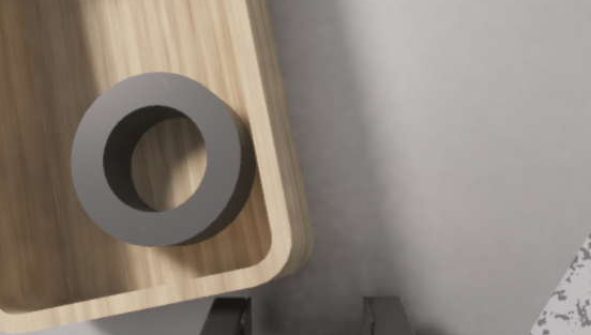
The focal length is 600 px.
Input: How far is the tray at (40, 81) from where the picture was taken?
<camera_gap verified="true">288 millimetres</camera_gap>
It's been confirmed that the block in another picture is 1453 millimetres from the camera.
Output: 288 millimetres.
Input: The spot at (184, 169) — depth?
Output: Roughly 271 millimetres.
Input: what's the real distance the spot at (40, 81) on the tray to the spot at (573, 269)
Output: Roughly 252 millimetres.
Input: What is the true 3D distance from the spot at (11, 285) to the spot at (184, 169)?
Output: Roughly 83 millimetres.
